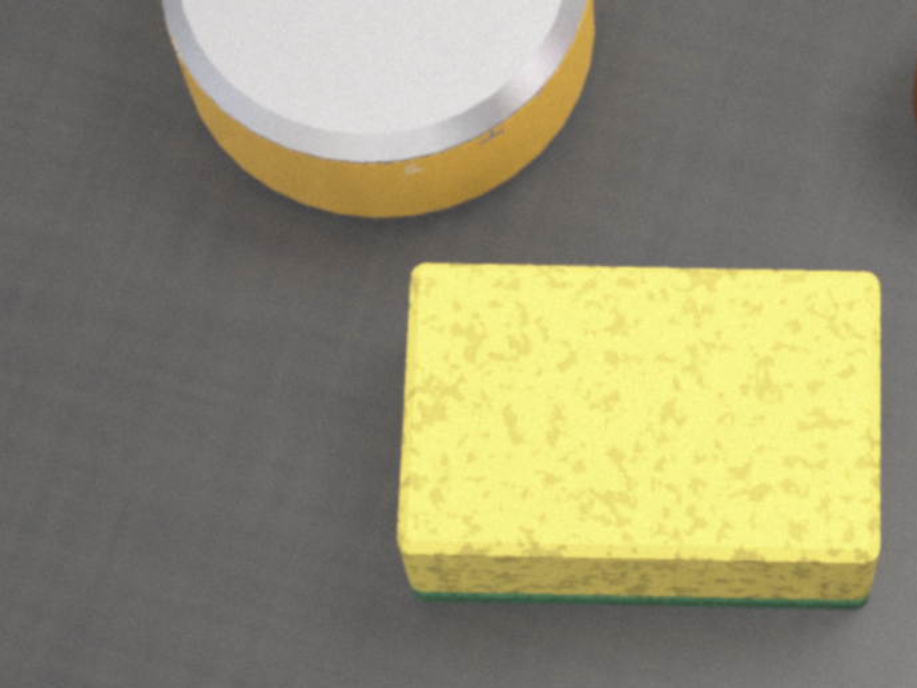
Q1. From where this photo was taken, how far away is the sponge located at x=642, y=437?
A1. Approximately 54.8 cm.

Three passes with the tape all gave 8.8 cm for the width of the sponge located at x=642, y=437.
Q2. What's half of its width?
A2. It works out to 4.4 cm.

